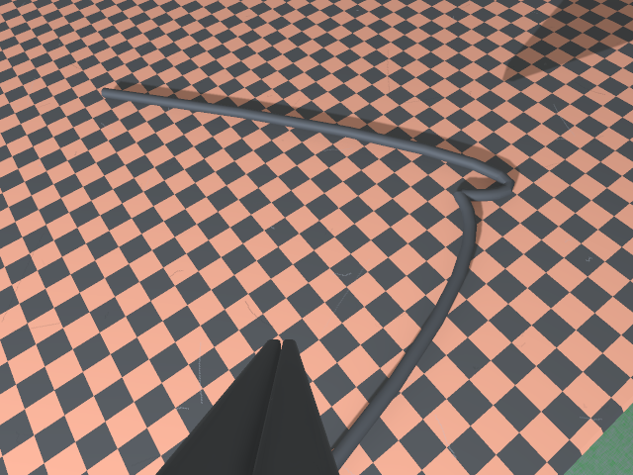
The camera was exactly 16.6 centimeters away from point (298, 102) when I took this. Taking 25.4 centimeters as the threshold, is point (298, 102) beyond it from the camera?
no
